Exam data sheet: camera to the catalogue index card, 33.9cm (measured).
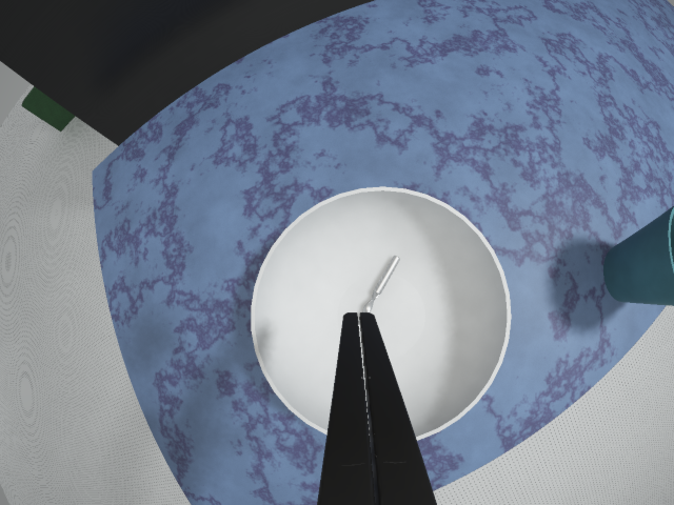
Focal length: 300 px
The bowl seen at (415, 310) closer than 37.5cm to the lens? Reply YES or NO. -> YES.
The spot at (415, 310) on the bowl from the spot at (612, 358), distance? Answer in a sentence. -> It's about 22cm.
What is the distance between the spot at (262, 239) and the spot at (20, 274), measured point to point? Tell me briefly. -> Estimated: 232.5cm.
